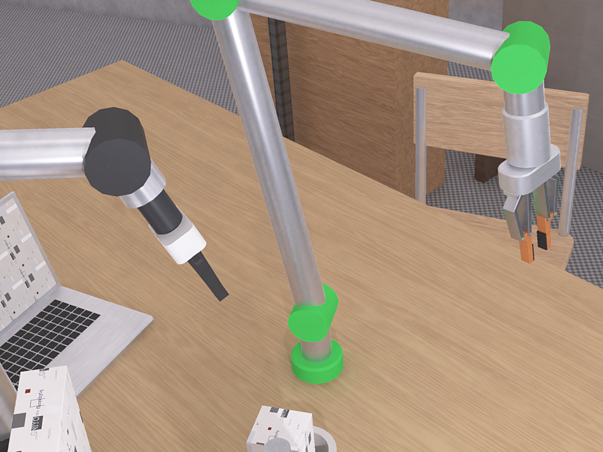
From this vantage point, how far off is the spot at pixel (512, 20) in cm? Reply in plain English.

It's 343 cm away.

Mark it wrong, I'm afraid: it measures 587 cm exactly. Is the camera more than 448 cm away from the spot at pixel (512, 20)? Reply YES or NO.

YES

